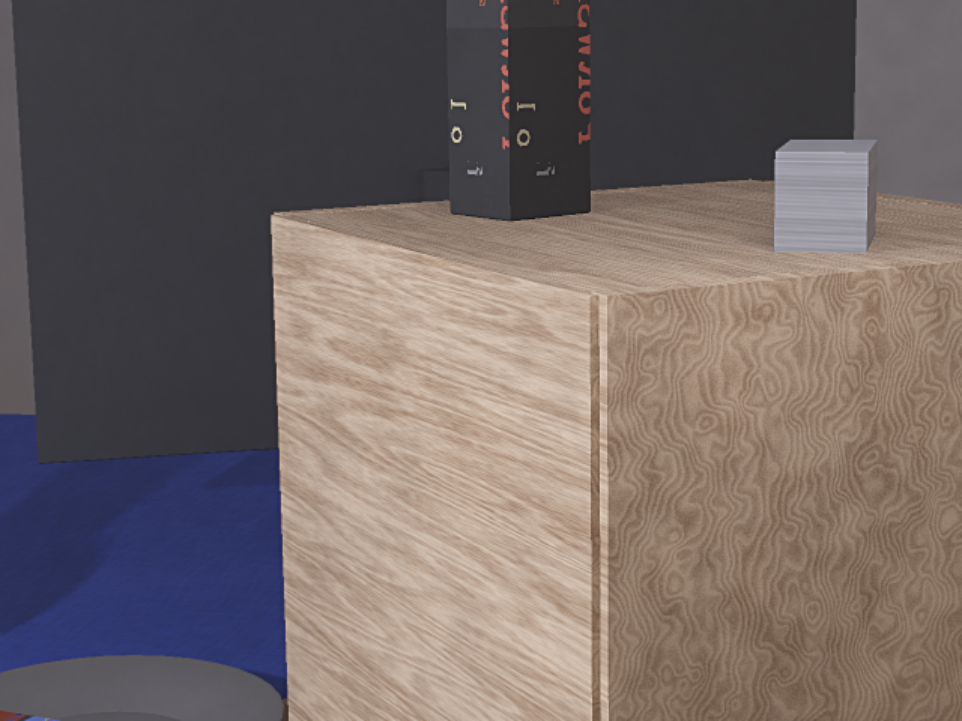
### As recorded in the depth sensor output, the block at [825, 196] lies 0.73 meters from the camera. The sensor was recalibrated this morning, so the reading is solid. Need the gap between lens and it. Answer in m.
0.73 meters

